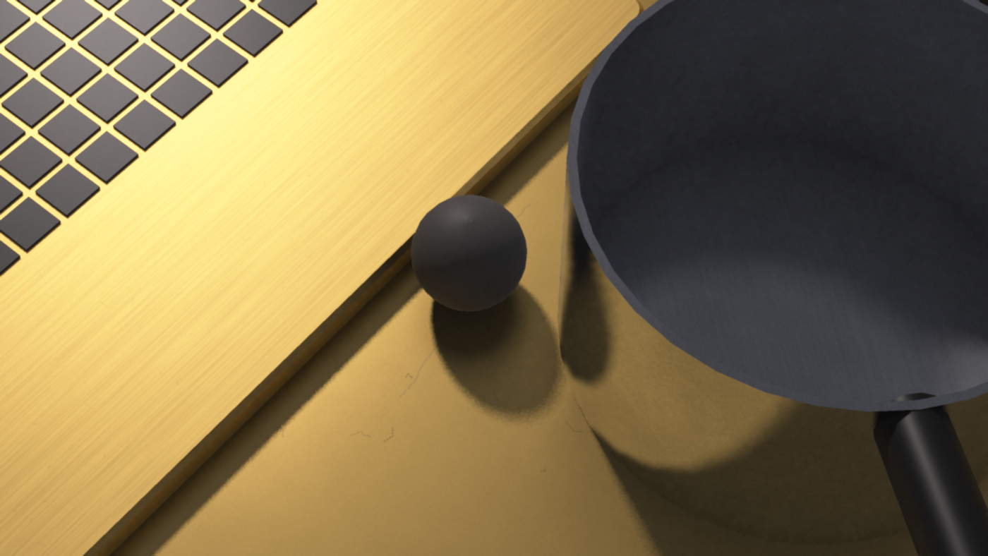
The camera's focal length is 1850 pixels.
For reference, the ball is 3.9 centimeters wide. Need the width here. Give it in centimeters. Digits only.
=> 3.9
